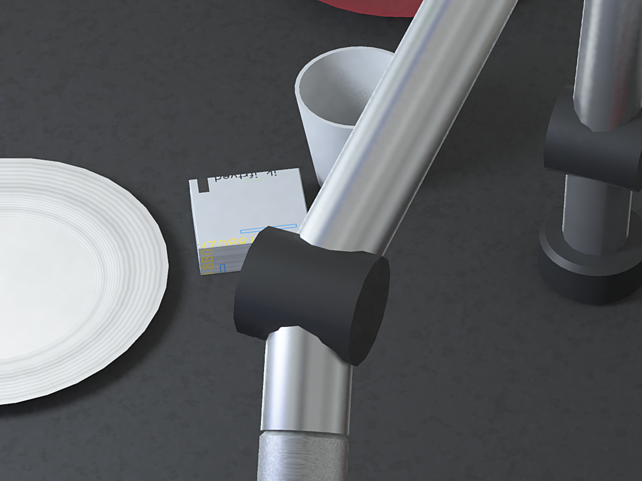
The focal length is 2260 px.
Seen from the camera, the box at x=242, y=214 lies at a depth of 62.3 inches.
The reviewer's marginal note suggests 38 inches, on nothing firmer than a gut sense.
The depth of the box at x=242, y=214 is 62.3 inches.
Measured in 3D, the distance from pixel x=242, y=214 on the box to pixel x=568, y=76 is 11.8 inches.
